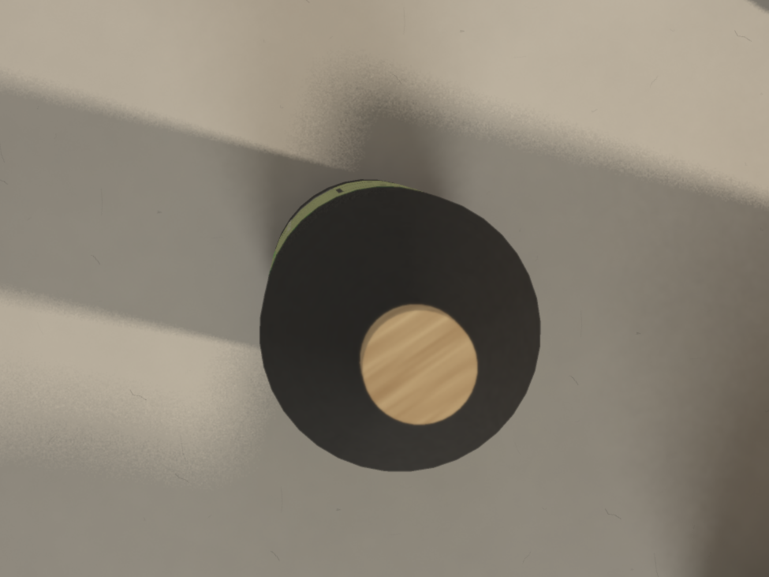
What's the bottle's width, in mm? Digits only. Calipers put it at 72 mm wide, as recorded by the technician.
72

